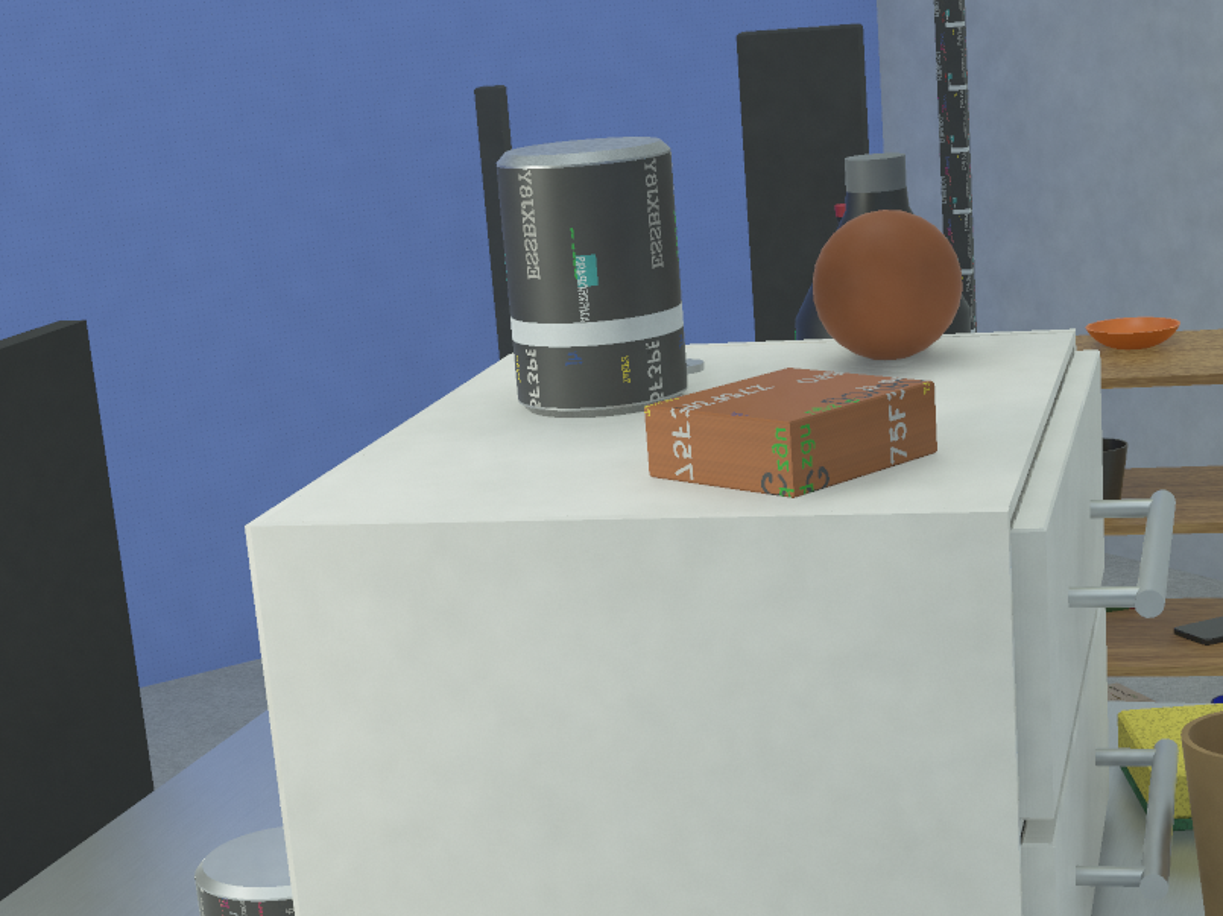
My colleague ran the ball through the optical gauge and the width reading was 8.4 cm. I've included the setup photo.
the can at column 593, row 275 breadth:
9.4 cm.
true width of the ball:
8.4 cm.
